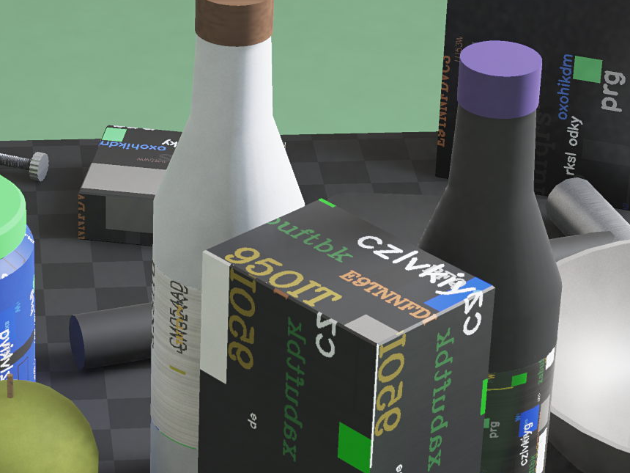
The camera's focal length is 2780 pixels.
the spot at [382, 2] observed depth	144.1 inches
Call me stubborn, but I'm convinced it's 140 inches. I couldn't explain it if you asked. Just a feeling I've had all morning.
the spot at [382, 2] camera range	144.1 inches
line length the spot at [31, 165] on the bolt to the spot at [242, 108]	13.8 inches
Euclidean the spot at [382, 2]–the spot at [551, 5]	91.1 inches
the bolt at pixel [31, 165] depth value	54.8 inches
